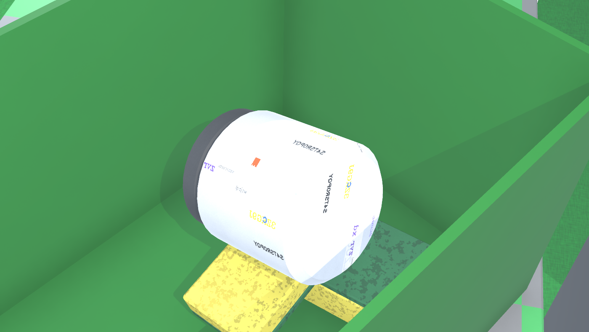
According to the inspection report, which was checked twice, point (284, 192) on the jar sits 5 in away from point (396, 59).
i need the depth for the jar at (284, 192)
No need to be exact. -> approximately 13 in
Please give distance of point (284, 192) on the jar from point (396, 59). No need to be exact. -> 5 in
